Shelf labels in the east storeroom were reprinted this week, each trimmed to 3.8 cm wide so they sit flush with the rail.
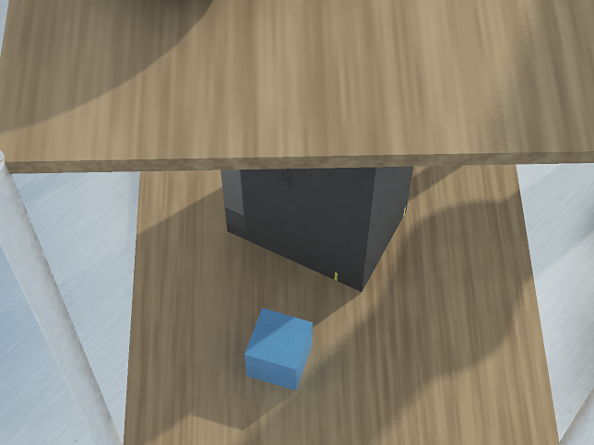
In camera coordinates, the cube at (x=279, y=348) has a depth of 59 cm.
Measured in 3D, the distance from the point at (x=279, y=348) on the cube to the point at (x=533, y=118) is 28 cm.
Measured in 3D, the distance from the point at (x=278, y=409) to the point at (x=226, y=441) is 3 cm.
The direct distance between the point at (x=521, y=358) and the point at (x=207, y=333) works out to 18 cm.
